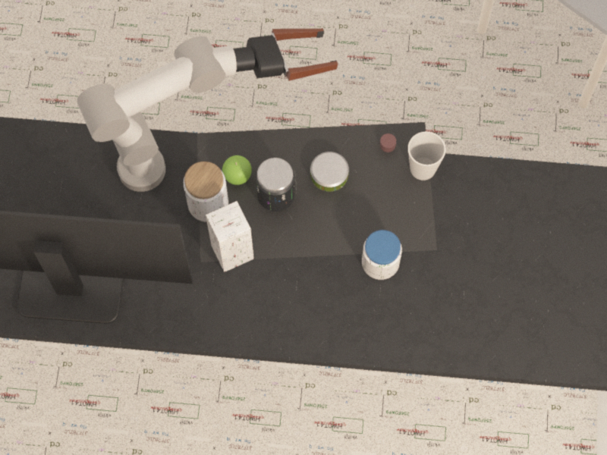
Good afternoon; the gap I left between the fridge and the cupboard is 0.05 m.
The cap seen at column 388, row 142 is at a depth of 3.08 m.
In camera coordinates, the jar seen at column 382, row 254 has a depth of 2.91 m.
